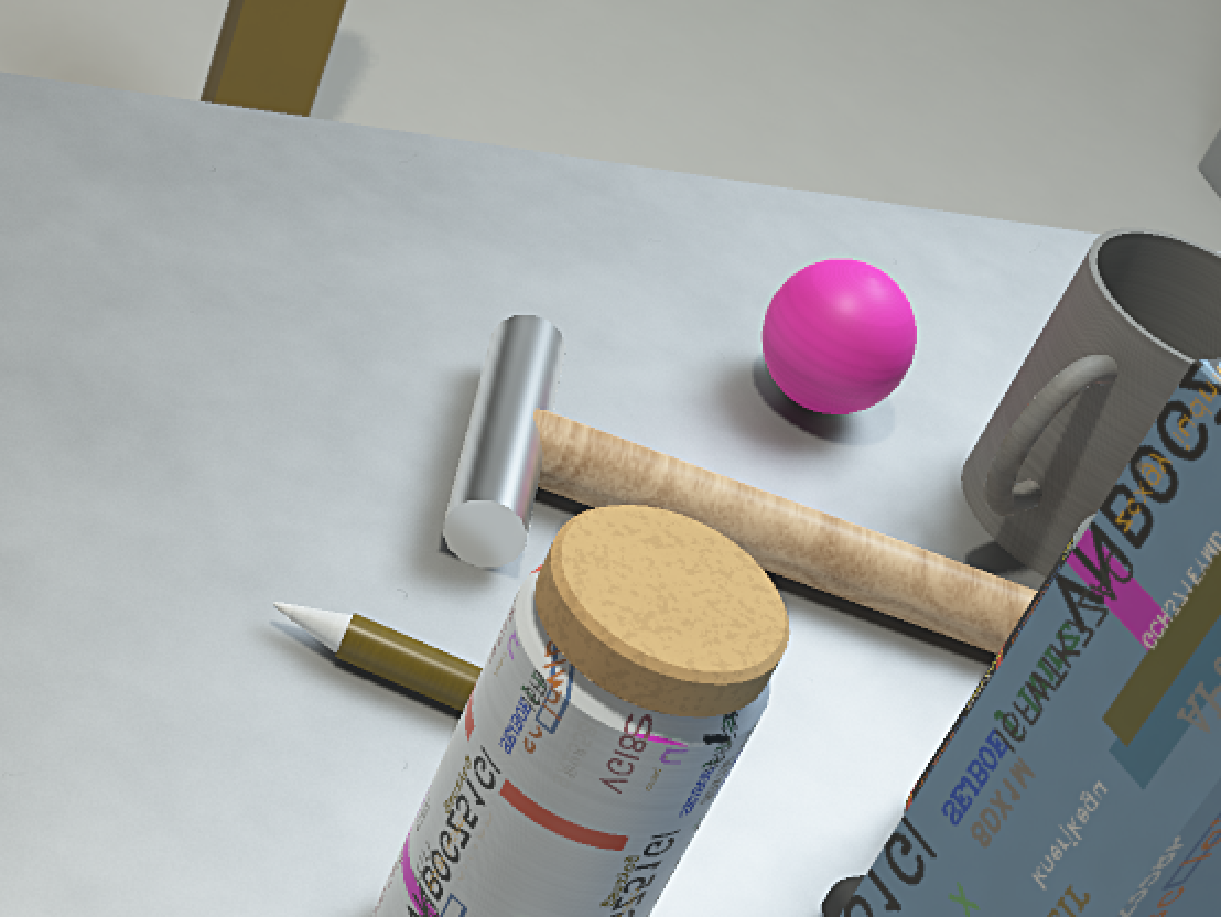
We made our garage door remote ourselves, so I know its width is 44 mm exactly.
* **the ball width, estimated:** 55 mm
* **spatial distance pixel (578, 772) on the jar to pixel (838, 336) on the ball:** 355 mm
